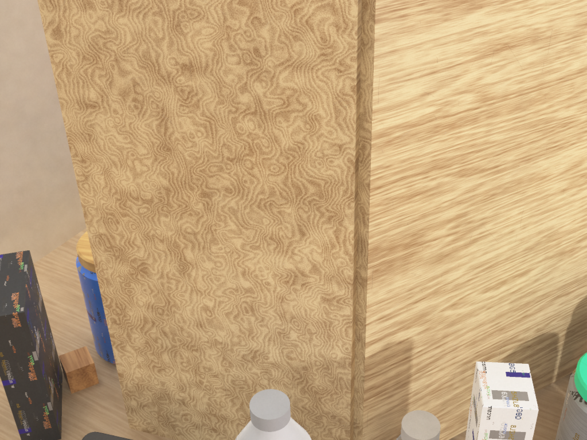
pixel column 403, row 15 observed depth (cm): 46.3
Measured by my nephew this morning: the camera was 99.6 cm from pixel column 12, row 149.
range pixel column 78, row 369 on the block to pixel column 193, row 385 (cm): 15.8
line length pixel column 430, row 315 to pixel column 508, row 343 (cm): 12.2
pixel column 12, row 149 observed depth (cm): 99.6
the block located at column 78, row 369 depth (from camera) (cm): 76.1
